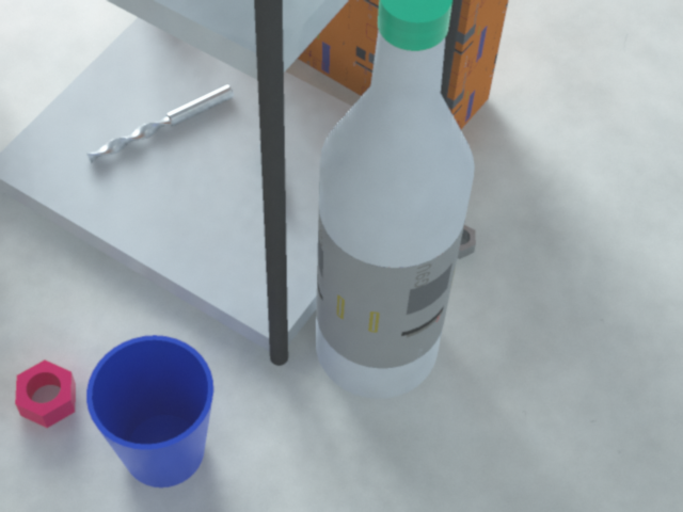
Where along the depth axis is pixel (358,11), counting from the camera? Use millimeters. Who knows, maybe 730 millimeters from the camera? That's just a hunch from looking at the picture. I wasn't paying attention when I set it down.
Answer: 792
